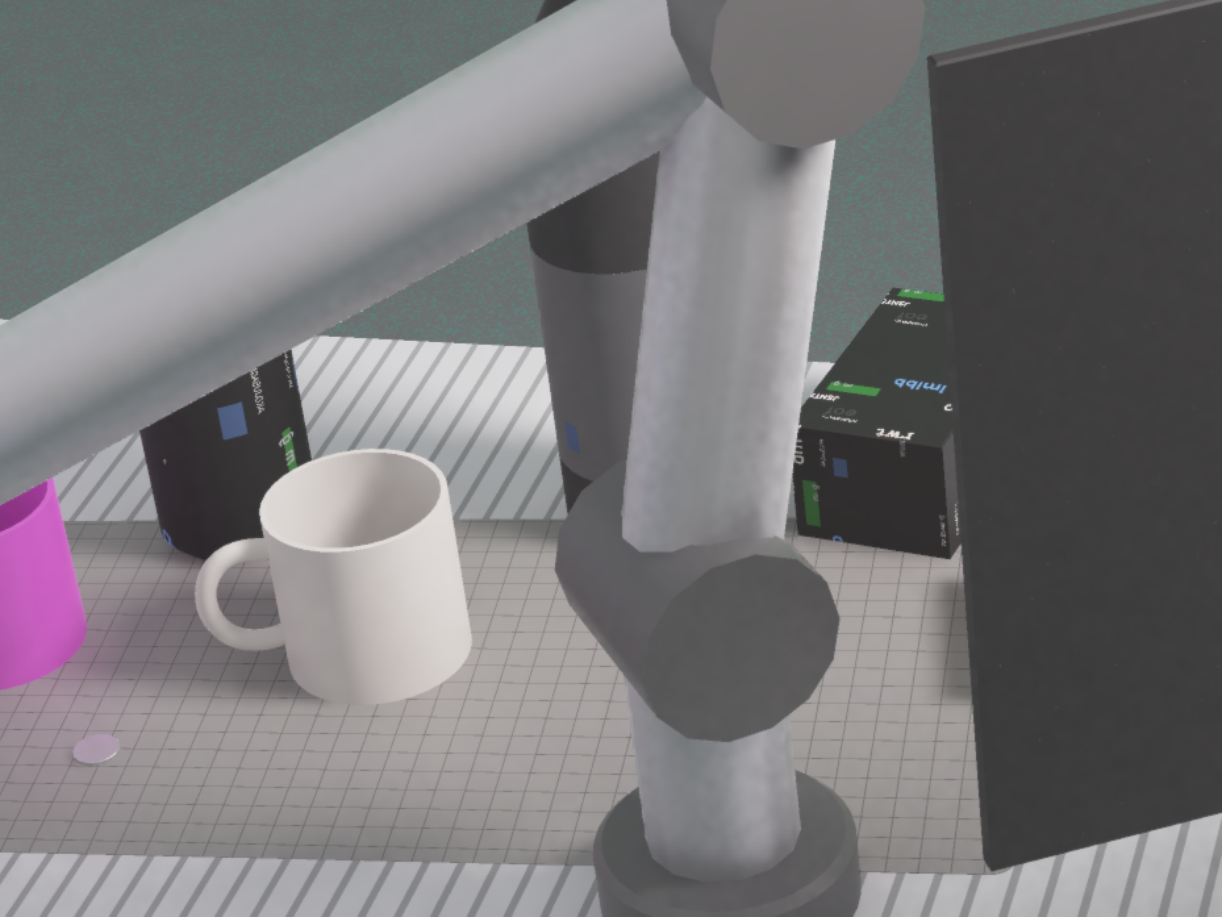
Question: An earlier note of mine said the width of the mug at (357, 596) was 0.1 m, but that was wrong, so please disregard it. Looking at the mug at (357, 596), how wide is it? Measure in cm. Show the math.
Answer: Depth: about 155.1 cm
Edges: (197, 604), (458, 562)
Size in the image = sqrt((458 - 197)^2 + (604 - 562)^2) = 264 px
Focal length: about 3400 px
True size = depth * size in the image / focal length = 155.1 * 264 / 3400 = 12.0 cm
